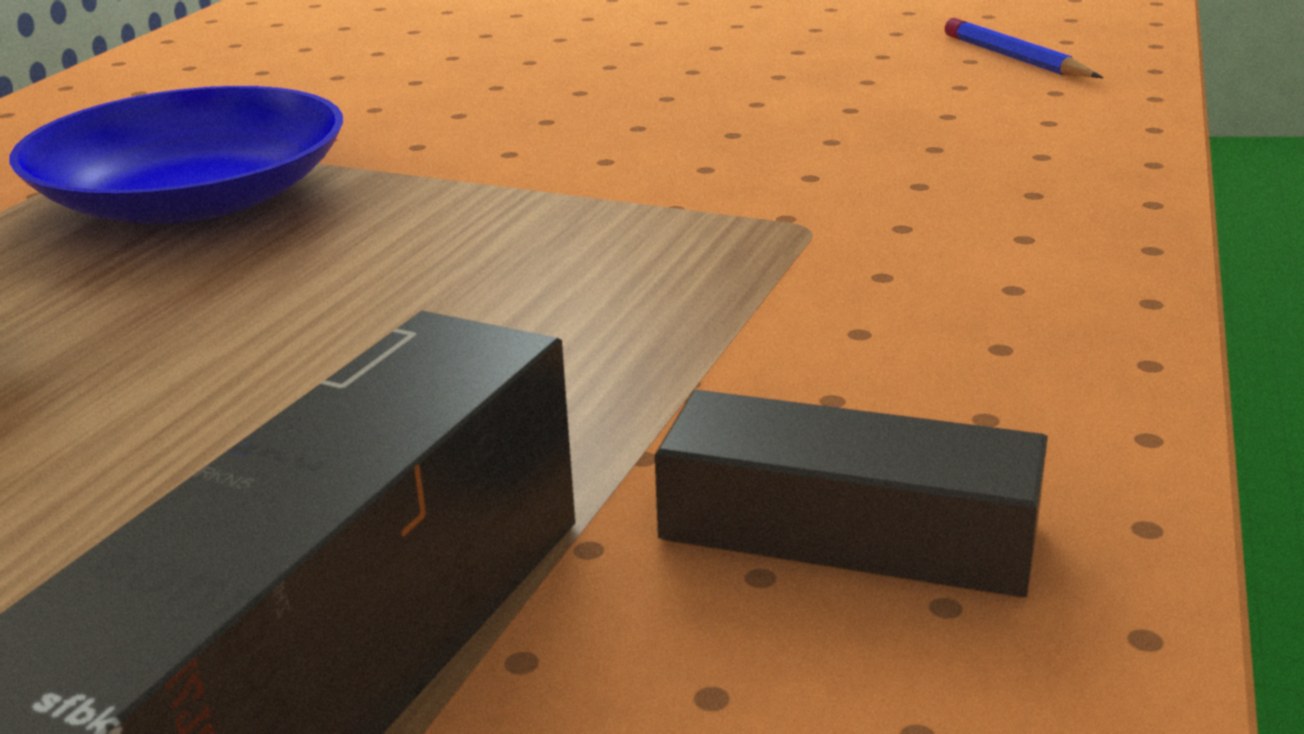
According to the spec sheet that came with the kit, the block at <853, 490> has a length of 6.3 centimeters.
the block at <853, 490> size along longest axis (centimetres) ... 6.3
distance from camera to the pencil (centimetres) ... 48.9
